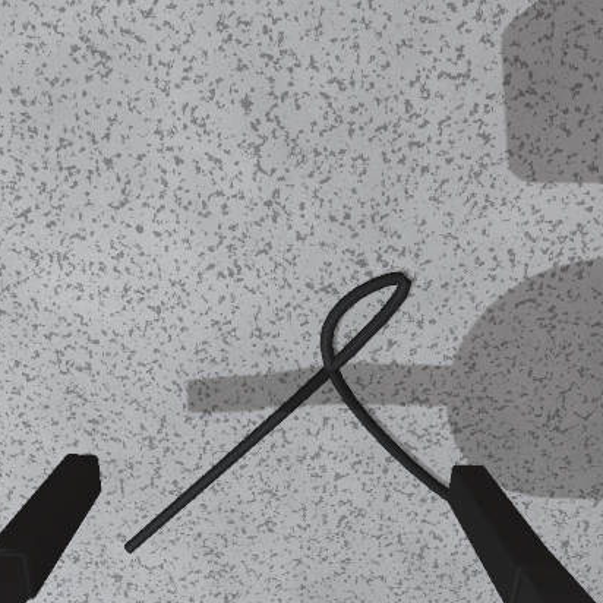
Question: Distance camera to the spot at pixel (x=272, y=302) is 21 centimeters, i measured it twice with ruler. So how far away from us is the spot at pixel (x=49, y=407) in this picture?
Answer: 21.6 centimeters

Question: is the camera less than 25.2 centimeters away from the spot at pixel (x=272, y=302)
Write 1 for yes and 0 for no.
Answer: 1

